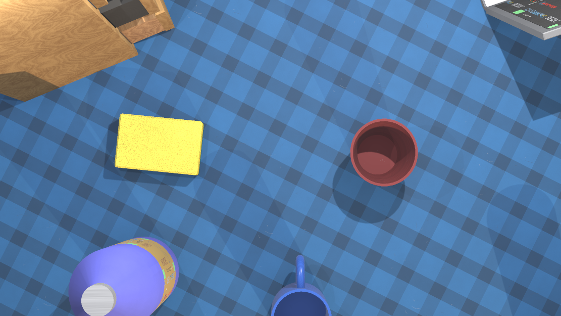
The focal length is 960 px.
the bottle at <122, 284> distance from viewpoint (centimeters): 92.4
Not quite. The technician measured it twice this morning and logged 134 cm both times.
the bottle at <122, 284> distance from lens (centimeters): 134
